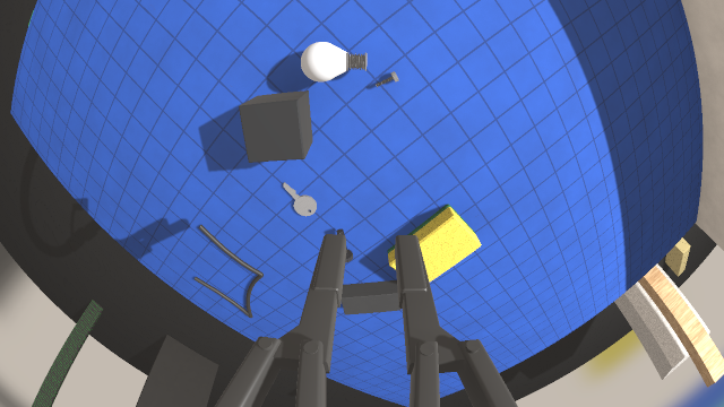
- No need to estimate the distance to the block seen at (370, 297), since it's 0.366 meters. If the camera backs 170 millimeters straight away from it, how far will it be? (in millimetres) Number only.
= 536
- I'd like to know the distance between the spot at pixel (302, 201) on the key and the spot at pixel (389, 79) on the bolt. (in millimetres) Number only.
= 161
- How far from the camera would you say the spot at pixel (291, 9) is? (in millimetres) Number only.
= 215
